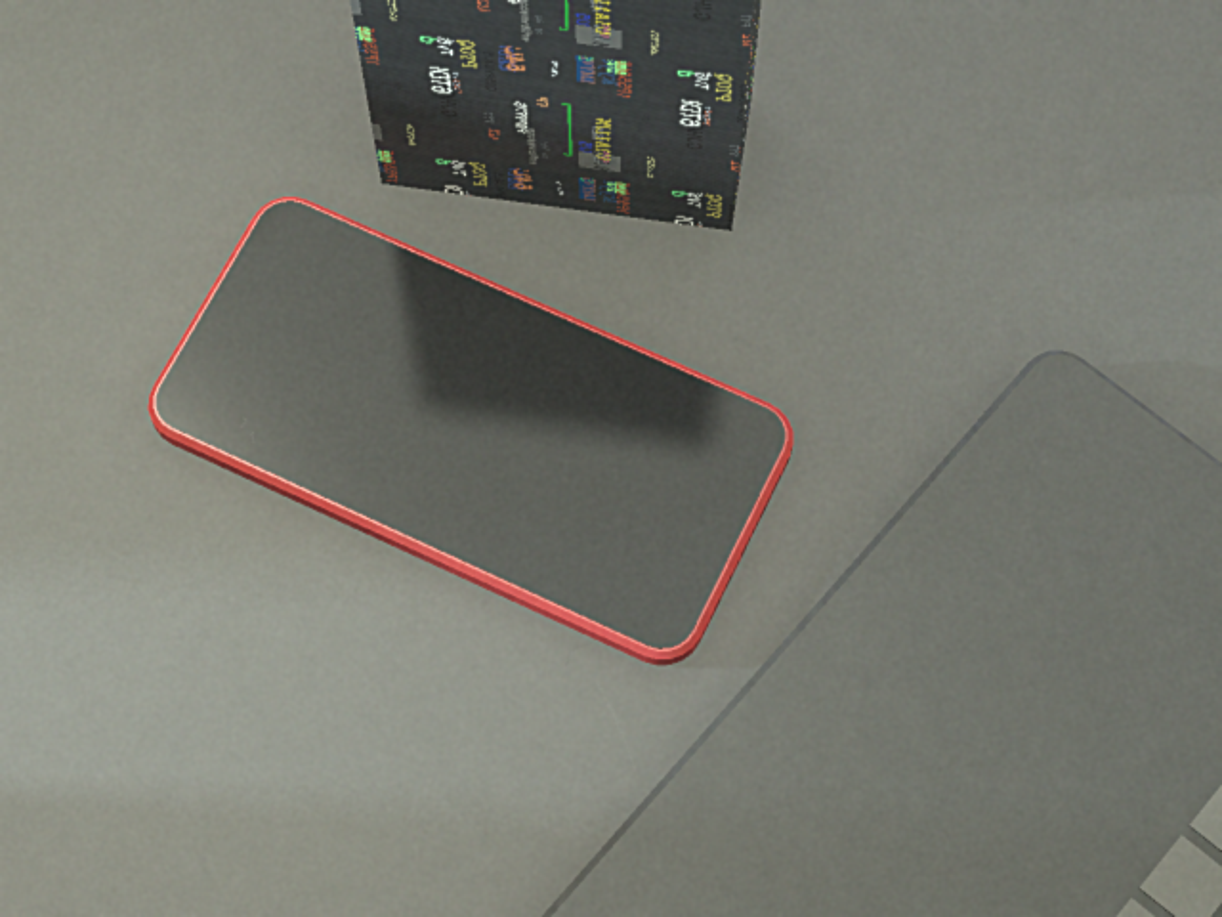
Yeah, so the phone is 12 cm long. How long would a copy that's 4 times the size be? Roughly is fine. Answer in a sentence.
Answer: That comes to 48 cm.
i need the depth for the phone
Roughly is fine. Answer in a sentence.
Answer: That's 53 cm.
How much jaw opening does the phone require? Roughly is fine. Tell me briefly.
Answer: 6 cm
